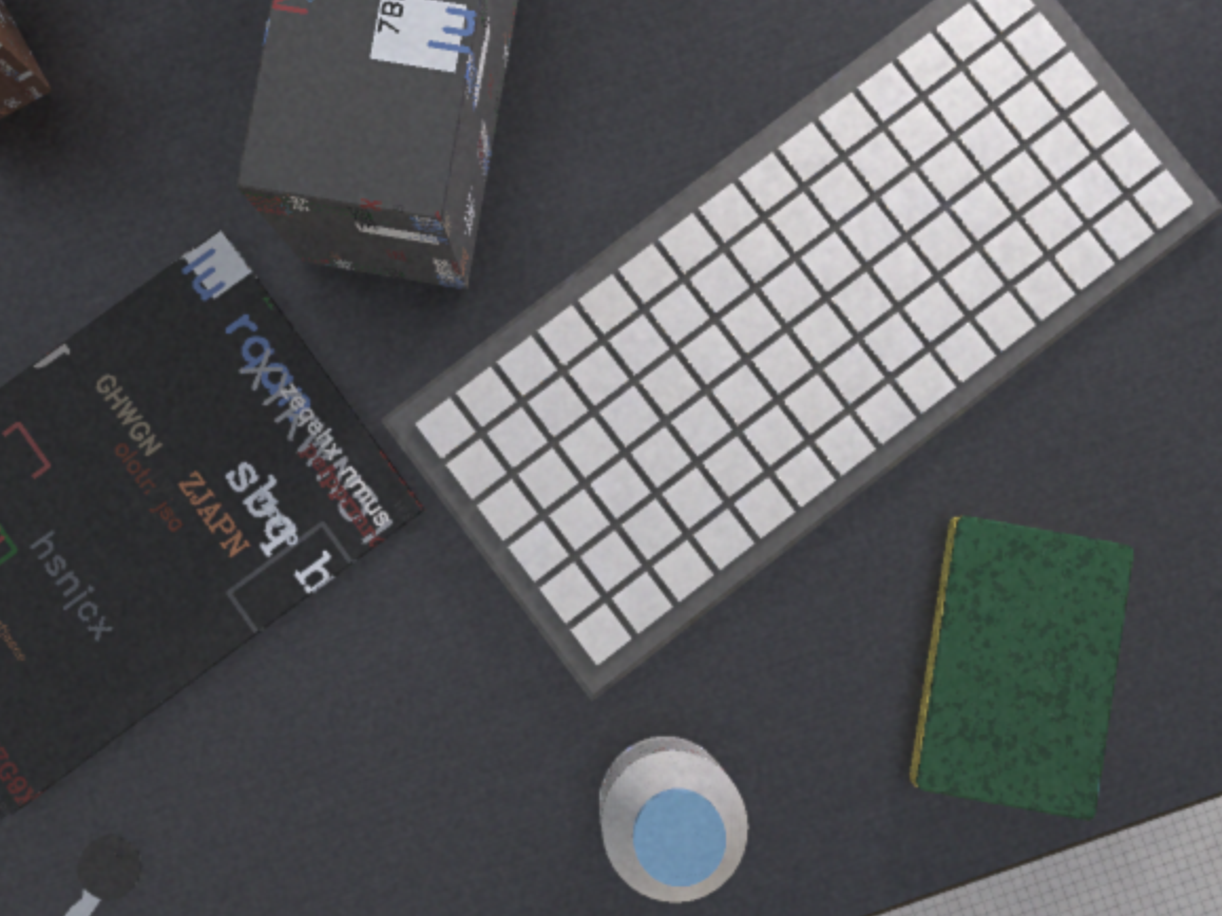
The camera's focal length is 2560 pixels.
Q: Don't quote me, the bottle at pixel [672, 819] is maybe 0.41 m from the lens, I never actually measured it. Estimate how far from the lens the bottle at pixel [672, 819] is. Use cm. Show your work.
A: True size ≈ 4.9 cm
Endpoints: (600, 818), (746, 818)
Size in pixels = 746 - 600 = 146 px
Distance from the camera = focal length × true size / size in pixels = 2560 × 4.9 / 146 = 85.9 cm
